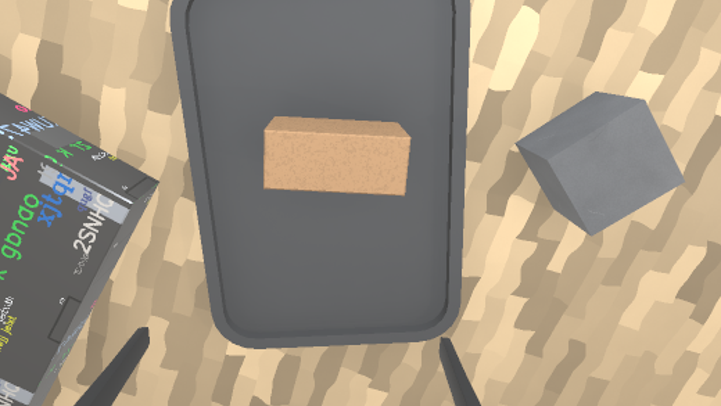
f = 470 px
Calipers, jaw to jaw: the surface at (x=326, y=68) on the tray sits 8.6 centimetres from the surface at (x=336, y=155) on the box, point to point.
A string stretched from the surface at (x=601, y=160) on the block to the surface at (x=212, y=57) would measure 28.9 centimetres.
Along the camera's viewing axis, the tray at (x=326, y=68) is 36 centimetres out.
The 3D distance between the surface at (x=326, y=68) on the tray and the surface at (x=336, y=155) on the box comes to 8.6 centimetres.
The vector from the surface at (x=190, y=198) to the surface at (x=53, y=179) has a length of 10.2 centimetres.
